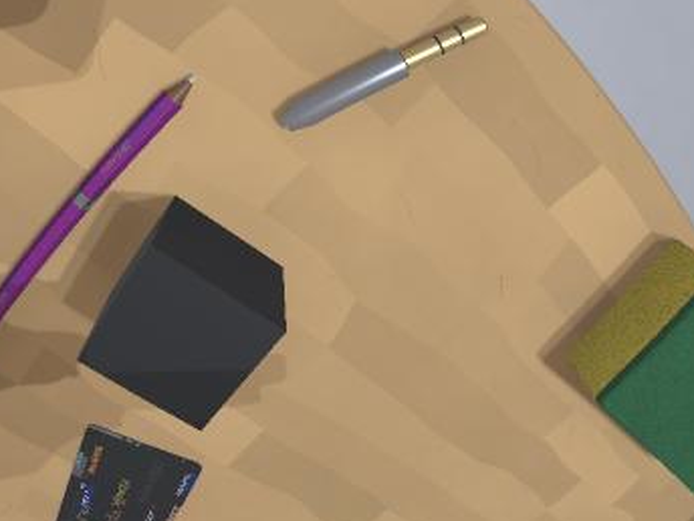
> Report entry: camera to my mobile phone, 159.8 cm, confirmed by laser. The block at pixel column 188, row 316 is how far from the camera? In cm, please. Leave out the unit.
15.9
